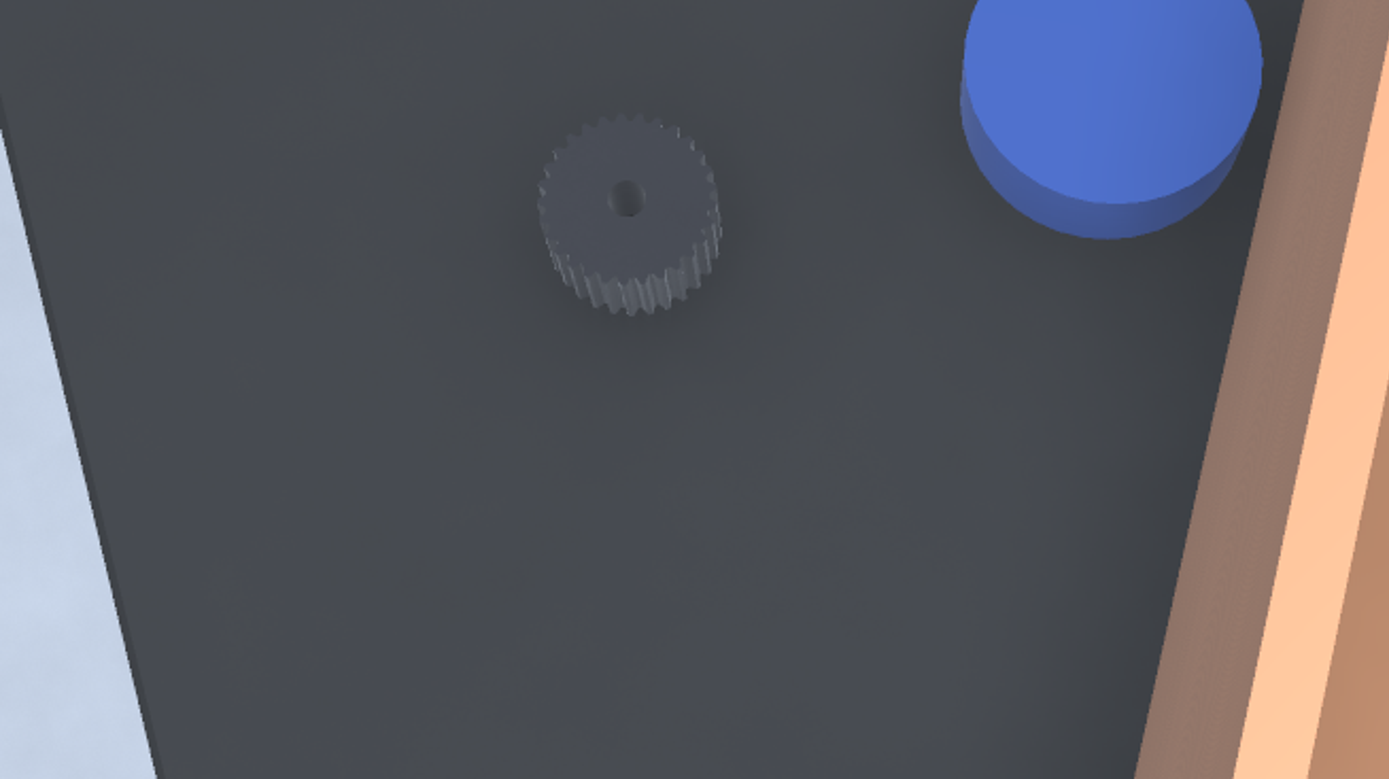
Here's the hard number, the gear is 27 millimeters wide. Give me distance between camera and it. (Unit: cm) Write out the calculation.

Real size = 2.7 cm (from the question)
Opposite edges: (542, 225), (717, 202)
Apparent size = √((717 − 542)² + (225 − 202)²) = 177 px
Focal length ≈ 3320 px
Distance = focal length × real size / apparent size = 3320 × 2.7 / 177 = 50.6 cm
